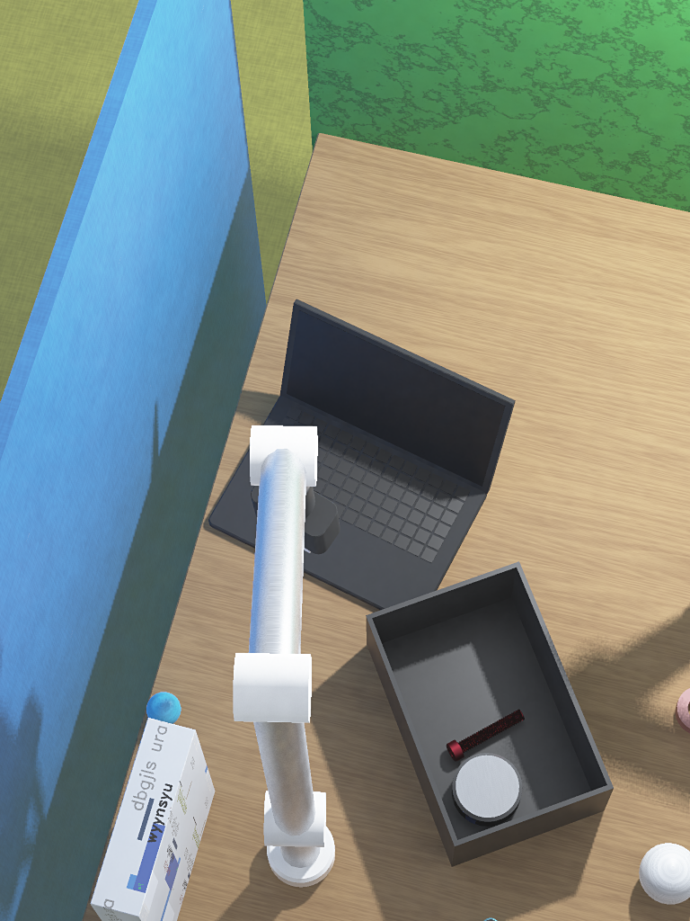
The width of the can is 0.08 m.
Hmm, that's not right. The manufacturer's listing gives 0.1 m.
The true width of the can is 0.1 m.
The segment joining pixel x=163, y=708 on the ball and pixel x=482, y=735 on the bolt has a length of 0.47 m.
